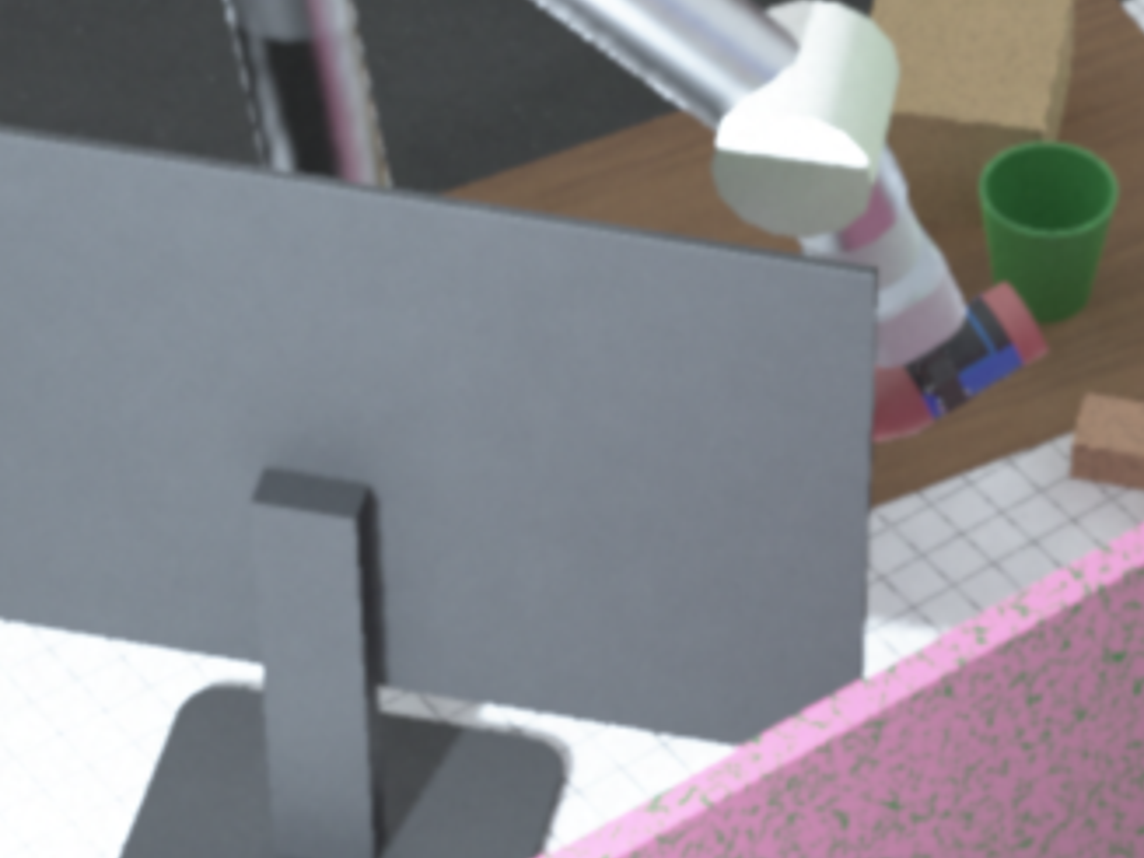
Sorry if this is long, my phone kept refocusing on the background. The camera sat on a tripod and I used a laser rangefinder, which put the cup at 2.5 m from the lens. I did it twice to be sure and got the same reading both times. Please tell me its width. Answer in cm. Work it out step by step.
Depth ~ 250.0 cm (your figure)
Endpoints: (988, 234), (1107, 234)
Span in pixels = 1107 - 988 = 119 px
Focal length ~ 5890 px
Actual span = depth * span in pixels / focal length = 250.0 * 119 / 5890 = 5.1 cm
